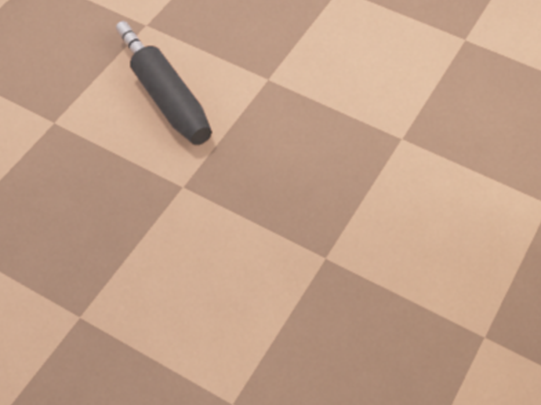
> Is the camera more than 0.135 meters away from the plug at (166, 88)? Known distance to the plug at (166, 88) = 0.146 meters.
yes
